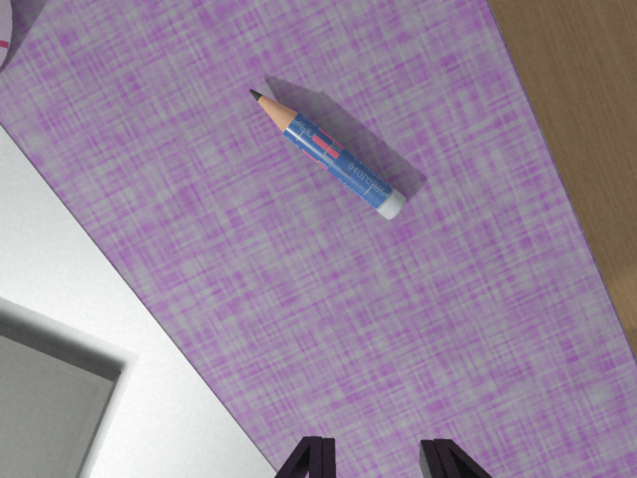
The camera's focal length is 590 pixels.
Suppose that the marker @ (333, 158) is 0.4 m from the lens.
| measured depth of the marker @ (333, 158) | 0.4 m |
